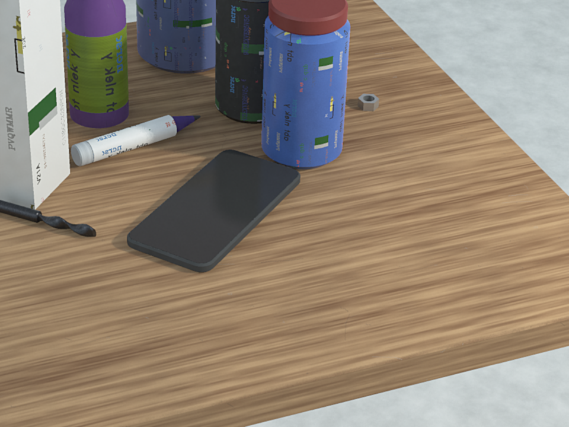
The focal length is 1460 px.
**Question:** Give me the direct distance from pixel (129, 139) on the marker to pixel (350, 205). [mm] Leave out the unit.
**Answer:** 194

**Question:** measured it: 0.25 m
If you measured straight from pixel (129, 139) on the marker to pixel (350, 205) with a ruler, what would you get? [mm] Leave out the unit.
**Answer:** 250

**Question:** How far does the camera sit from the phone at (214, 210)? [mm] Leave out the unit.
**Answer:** 1466

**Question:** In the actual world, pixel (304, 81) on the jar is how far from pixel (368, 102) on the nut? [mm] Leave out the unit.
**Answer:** 185

